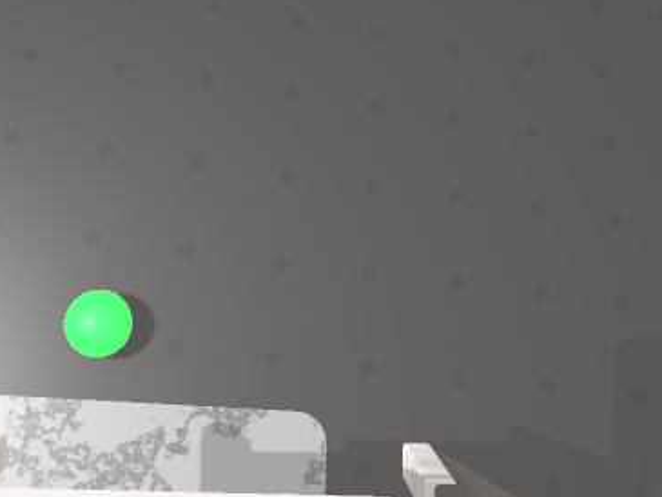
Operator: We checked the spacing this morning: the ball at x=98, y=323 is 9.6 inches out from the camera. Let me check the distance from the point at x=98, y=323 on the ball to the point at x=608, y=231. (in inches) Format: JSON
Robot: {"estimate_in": 10.4}
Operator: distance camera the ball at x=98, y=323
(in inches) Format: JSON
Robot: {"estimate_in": 9.6}
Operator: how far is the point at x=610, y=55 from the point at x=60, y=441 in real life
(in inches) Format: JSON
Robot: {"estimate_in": 14.1}
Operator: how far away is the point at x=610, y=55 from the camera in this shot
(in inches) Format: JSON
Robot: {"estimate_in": 15.1}
